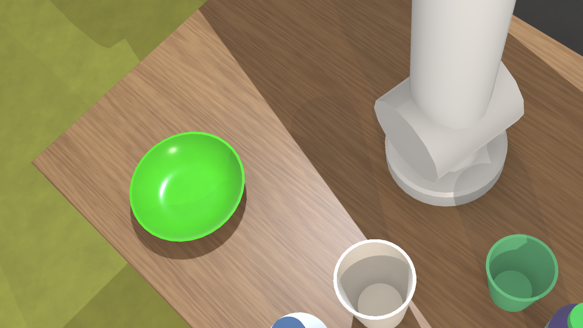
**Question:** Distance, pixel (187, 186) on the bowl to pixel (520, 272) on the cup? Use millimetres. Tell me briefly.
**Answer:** Straight line: 392 millimetres.

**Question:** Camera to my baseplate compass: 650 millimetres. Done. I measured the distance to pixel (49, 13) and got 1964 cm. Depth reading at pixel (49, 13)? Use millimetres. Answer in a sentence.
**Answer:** About 1964 millimetres, going by the photo. Is 1964 cm a typo?

